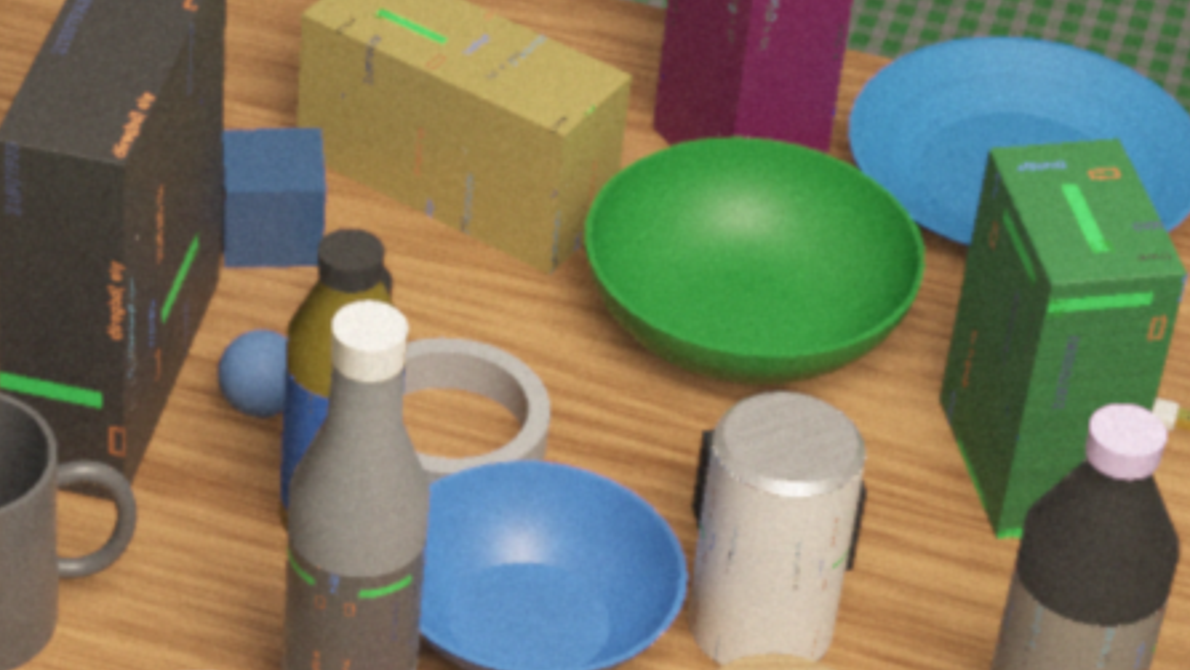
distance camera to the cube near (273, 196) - 1.91 m.
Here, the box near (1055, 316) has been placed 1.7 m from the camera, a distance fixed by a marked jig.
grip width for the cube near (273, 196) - 0.05 m.
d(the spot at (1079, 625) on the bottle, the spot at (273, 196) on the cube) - 0.5 m.
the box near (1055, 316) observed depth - 1.7 m.
